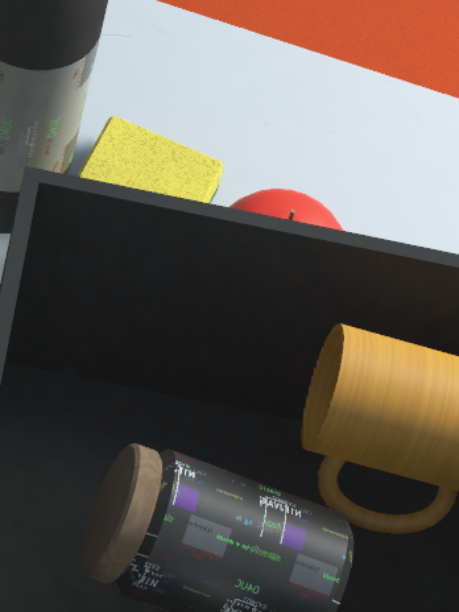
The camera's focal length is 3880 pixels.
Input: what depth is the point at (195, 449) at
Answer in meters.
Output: Approx. 2.14 m
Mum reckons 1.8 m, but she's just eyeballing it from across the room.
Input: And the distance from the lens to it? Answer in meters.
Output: Approx. 2.14 m
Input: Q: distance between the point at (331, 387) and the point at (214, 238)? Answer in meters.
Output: Approx. 0.1 m
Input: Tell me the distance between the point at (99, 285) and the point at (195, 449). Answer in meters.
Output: Approx. 0.12 m
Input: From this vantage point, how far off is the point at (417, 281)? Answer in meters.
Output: Approx. 2.05 m
